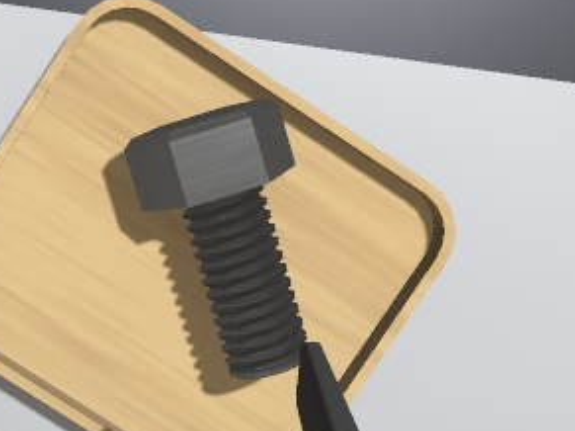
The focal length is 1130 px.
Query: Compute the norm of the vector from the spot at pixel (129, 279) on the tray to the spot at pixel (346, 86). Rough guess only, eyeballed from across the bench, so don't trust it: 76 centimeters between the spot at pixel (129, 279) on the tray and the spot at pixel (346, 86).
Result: 7 centimeters
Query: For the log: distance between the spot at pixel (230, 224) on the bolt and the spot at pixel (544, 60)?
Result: 9 centimeters
